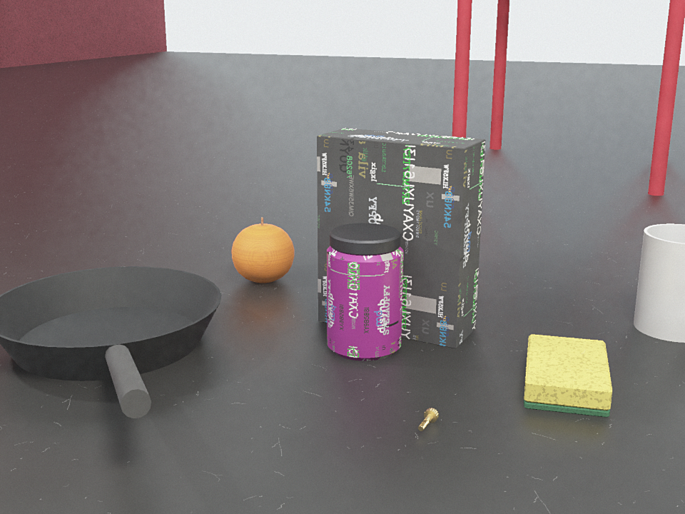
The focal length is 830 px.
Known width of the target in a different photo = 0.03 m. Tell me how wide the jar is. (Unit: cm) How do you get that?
Depth ~ 82.7 cm
Endpoints: (327, 291), (402, 291)
Apparent size = 402 - 327 = 75 px
Physical size = depth * apparent size / focal length = 82.7 * 75 / 830 = 7.5 cm
